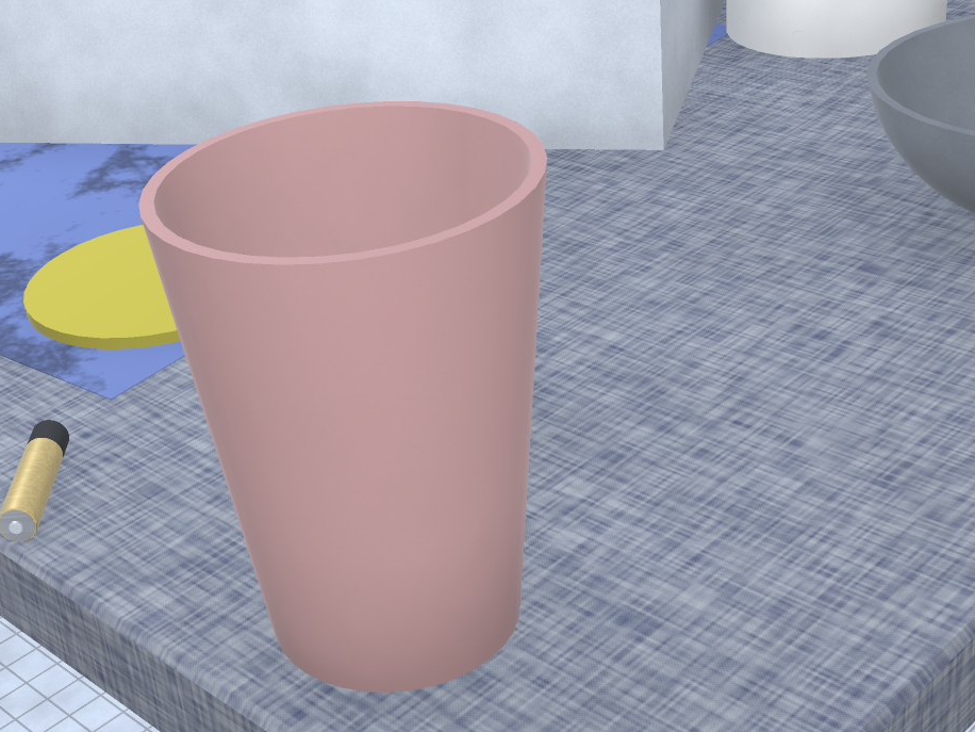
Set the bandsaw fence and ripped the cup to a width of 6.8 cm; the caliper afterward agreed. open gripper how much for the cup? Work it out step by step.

True span = 6.8 cm, as given
Answer: 6.8 cm
